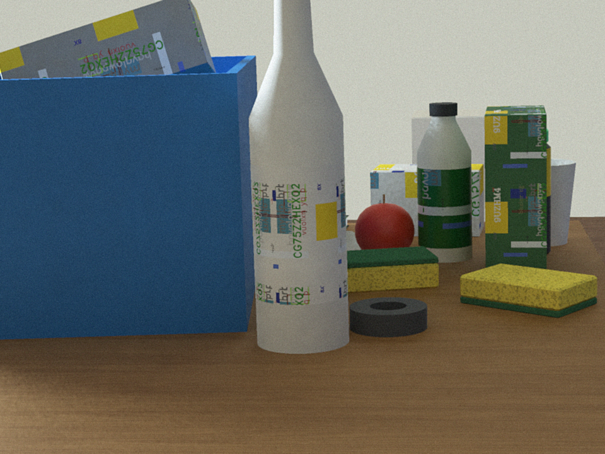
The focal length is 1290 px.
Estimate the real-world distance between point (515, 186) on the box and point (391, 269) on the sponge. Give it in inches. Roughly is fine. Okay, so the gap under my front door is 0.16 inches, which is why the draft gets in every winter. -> 6
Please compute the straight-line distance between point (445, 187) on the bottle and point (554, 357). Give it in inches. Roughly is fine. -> 15
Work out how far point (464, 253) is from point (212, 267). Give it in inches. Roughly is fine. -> 15
